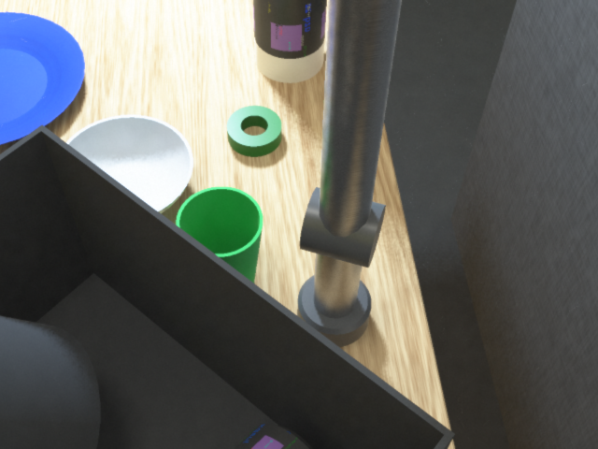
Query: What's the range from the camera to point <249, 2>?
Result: 106.6 centimeters.
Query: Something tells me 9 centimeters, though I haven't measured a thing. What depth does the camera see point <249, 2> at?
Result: 106.6 centimeters.
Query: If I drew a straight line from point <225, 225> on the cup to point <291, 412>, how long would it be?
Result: 20.3 centimeters.
